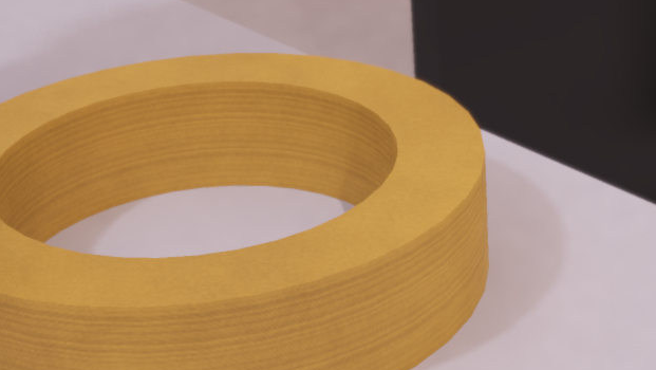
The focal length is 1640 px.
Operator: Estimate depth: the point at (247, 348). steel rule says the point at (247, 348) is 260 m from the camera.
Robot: About 263 mm, going by the photo. Is 260 m a typo?
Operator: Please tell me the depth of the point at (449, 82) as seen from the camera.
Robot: 1907 mm
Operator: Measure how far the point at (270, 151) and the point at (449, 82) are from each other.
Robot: 1573 mm
